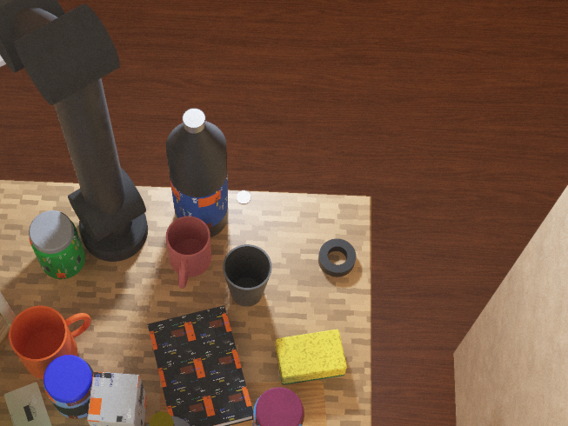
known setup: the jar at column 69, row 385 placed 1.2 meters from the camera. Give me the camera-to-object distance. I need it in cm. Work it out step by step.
Distance ≈ 120.0 cm (given)
No estimate is needed, so the answer is 120.0 cm.
